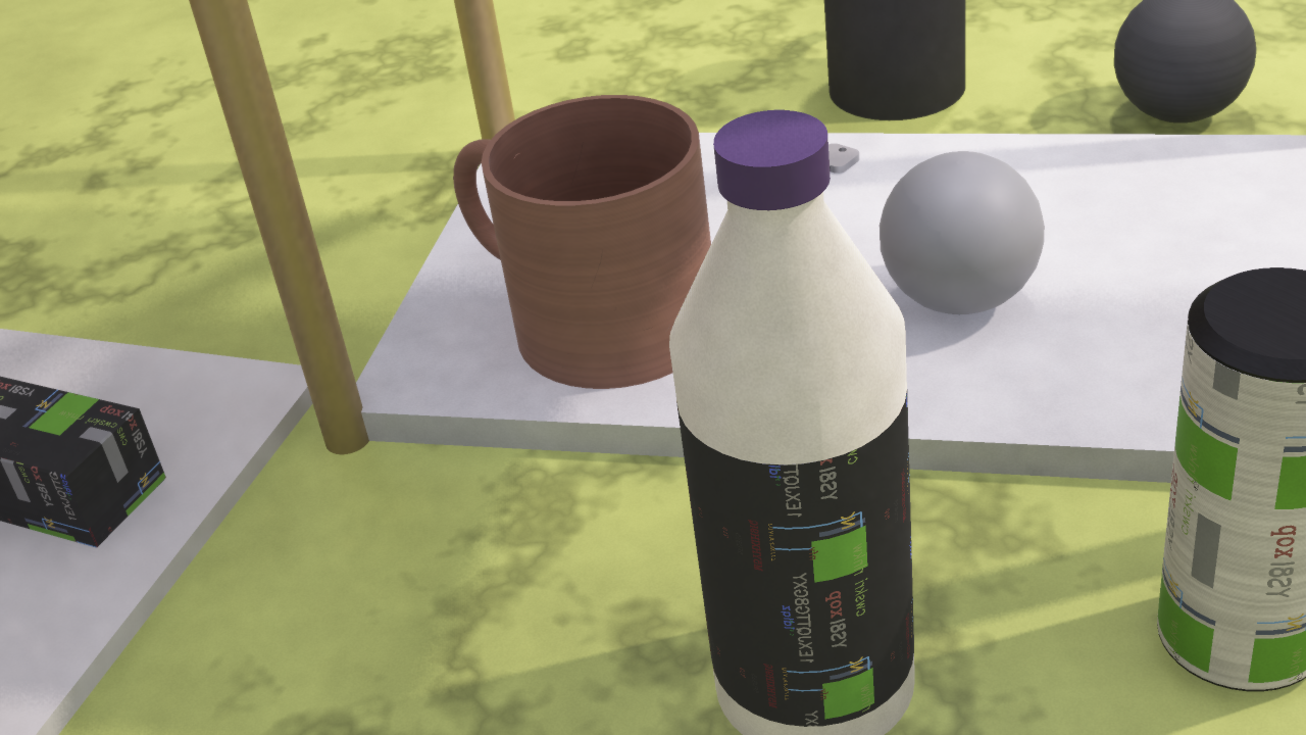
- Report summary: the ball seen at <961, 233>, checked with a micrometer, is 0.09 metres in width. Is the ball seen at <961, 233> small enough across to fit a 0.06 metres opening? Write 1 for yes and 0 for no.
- 0
